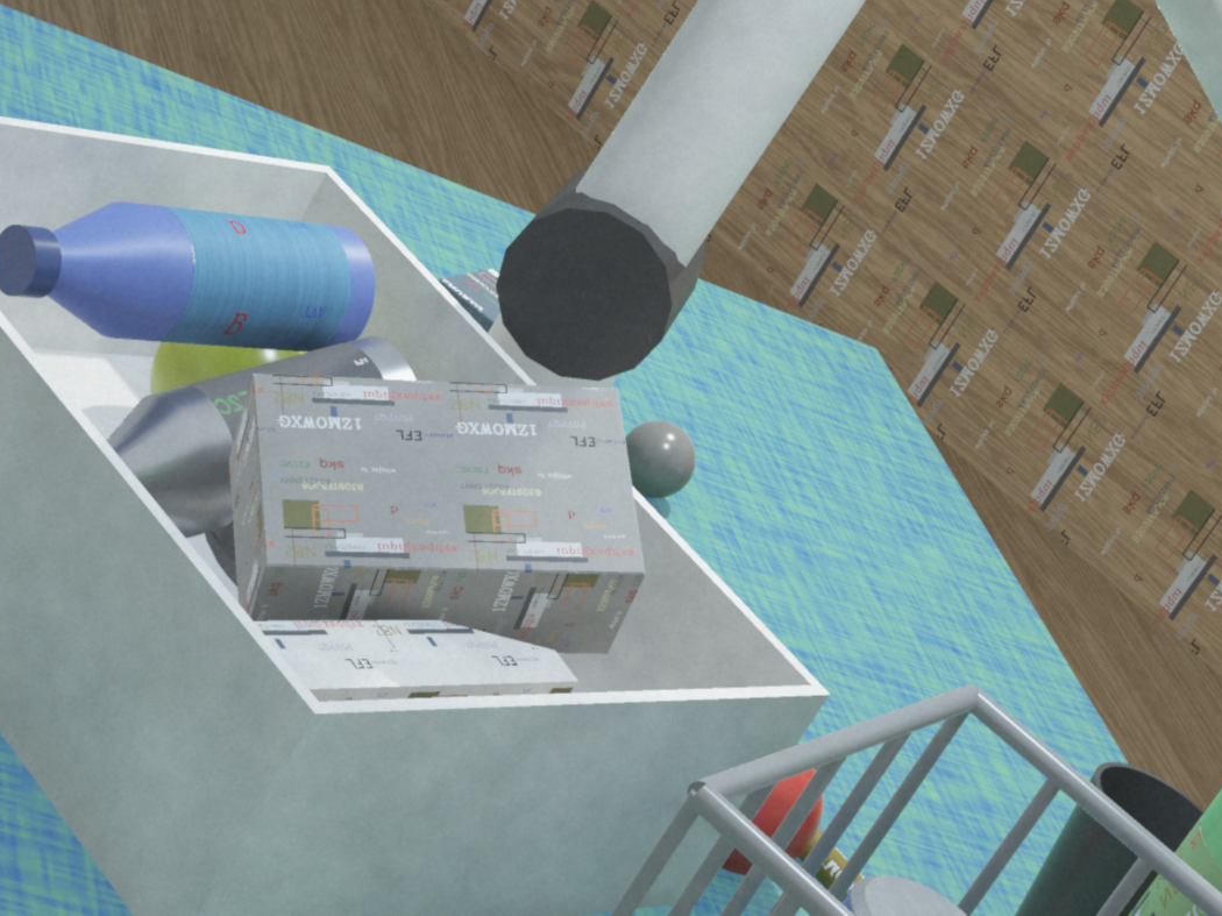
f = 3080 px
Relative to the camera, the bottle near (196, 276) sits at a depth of 131 centimeters.
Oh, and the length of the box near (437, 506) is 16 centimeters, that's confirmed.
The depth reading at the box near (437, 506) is 119 centimeters.
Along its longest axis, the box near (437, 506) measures 16 centimeters.
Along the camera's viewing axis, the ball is 162 centimeters out.
